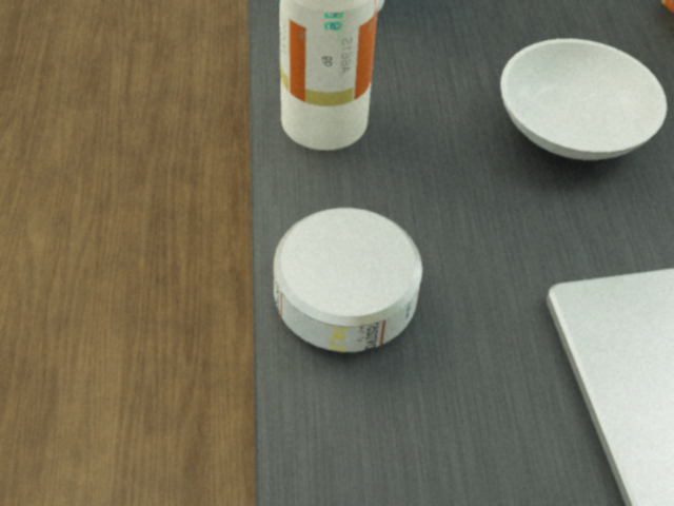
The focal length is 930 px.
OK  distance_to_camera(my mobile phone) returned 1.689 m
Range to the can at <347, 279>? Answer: 0.52 m
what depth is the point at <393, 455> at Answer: 0.493 m
